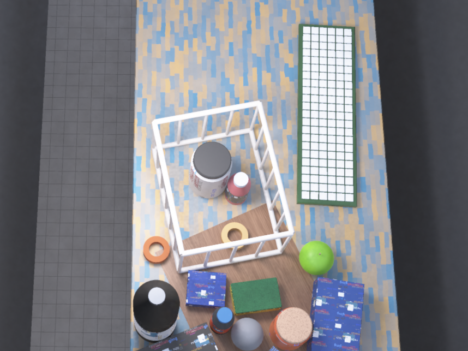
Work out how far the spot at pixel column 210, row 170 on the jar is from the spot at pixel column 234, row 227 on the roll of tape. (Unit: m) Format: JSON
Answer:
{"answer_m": 0.17}
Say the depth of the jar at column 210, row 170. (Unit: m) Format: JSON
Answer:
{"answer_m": 1.88}
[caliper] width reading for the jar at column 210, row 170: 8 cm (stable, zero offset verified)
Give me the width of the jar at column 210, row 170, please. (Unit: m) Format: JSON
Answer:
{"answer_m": 0.08}
